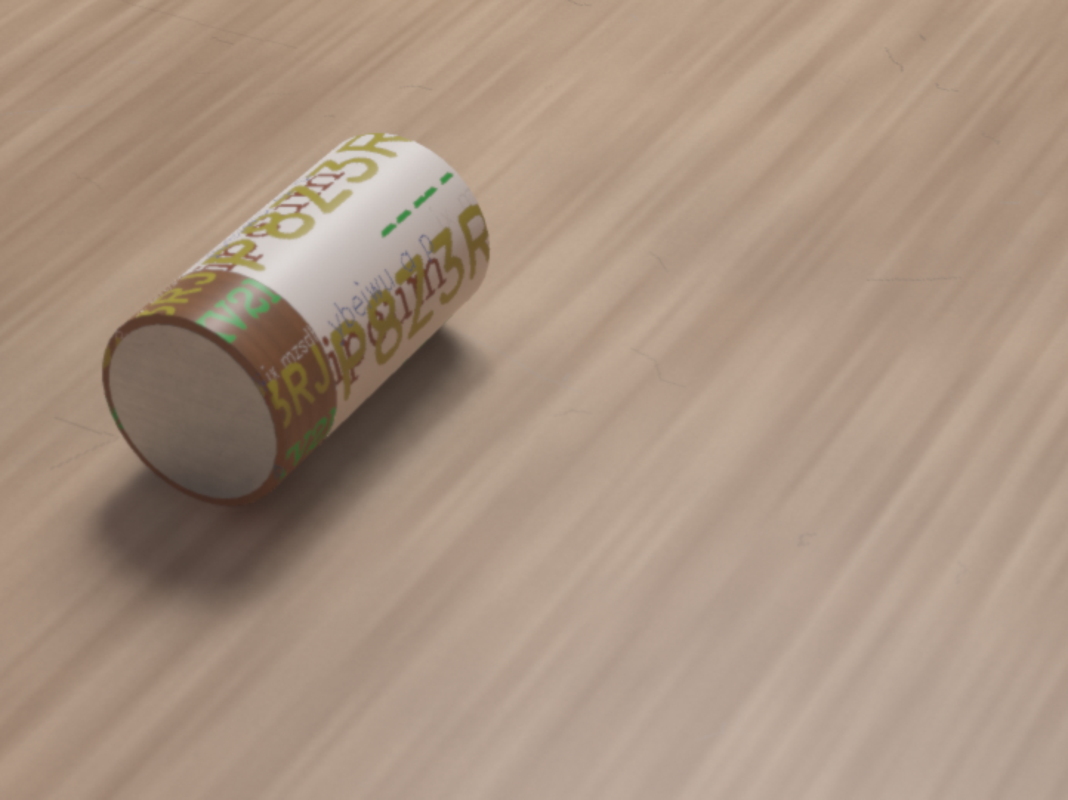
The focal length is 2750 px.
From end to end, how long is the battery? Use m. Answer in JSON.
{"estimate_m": 0.068}
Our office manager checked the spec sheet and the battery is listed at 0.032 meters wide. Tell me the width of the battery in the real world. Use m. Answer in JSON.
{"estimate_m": 0.032}
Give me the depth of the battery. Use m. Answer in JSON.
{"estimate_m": 0.407}
